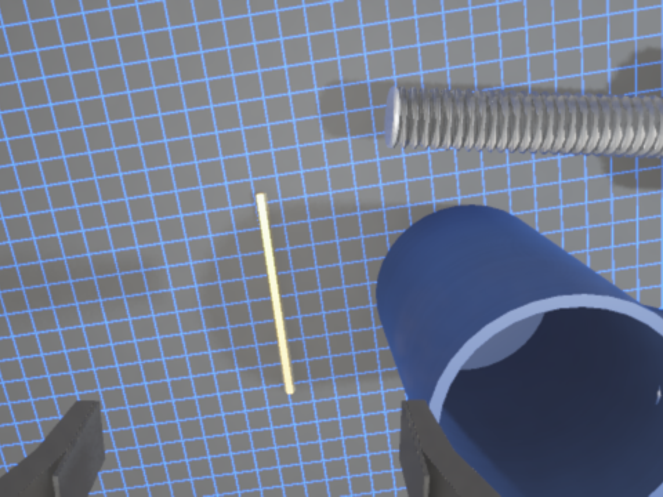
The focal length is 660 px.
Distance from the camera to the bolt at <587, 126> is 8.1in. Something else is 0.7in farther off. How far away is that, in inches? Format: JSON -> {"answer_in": 8.8}
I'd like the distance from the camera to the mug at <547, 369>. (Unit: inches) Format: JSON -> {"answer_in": 9.2}
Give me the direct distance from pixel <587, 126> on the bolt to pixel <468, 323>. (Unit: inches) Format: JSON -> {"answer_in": 3.3}
